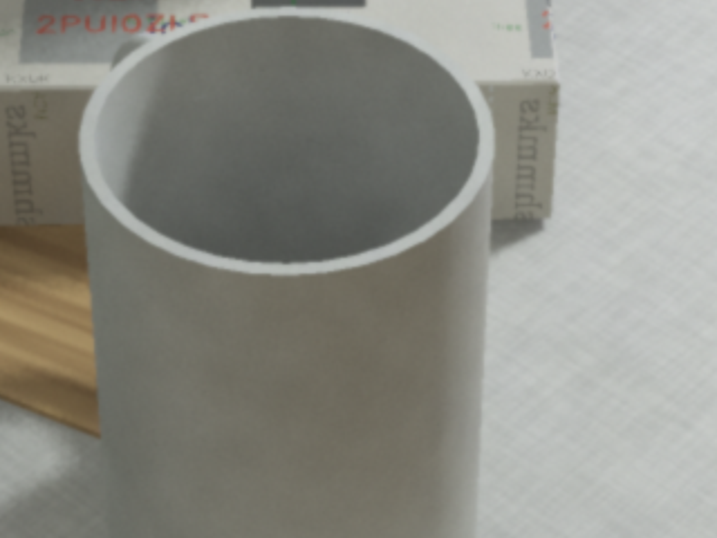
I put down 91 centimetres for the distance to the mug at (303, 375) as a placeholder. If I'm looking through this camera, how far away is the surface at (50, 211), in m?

0.753 m, roughly.

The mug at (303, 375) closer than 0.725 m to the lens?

Yes.

